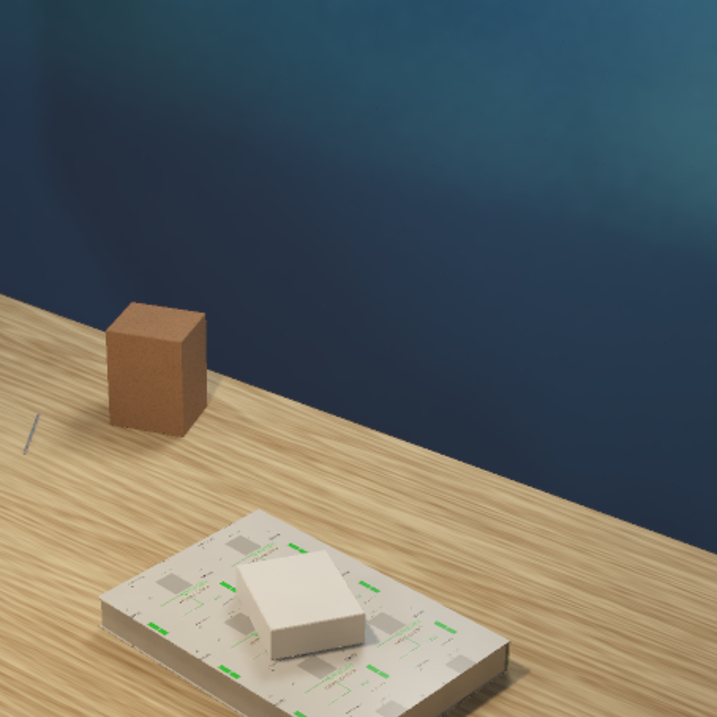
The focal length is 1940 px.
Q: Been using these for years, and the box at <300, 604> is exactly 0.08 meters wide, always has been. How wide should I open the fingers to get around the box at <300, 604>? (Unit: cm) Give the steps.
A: Physical span: about 8.0 cm (your figure)
Answer: 8.0 cm
